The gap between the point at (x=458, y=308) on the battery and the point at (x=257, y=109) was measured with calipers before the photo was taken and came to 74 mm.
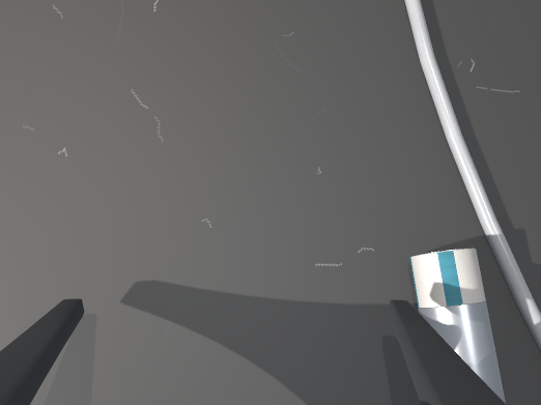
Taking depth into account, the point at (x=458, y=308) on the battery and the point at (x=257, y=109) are 74 mm apart.
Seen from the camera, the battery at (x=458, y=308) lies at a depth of 107 mm.
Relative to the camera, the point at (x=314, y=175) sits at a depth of 125 mm.
